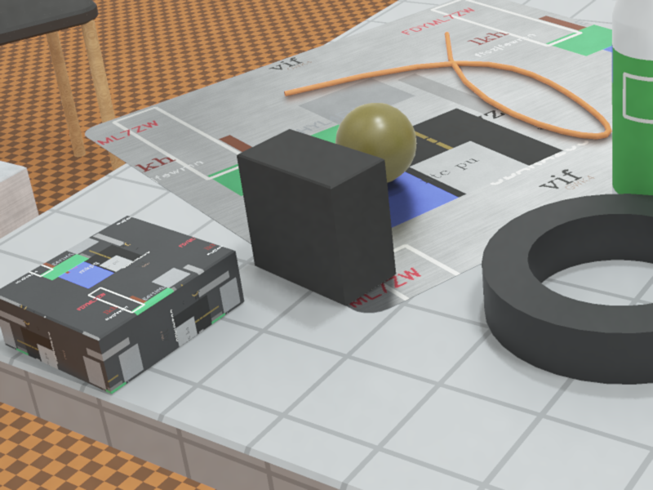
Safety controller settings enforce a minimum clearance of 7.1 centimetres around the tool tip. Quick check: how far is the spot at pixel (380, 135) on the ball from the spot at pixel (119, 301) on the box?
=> 17.5 centimetres
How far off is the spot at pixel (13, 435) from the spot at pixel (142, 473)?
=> 25.8 centimetres
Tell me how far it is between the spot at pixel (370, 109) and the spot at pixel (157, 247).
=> 14.4 centimetres
